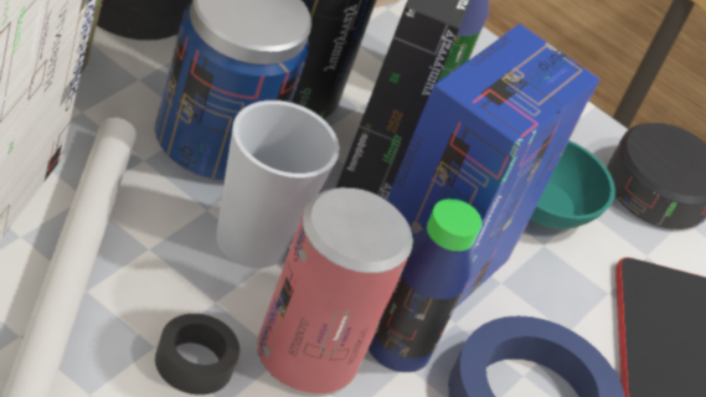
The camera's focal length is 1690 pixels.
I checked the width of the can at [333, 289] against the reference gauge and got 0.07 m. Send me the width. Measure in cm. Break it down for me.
Physical size: about 7.0 cm (your figure)
There's nothing to calculate: the width is 7.0 cm.
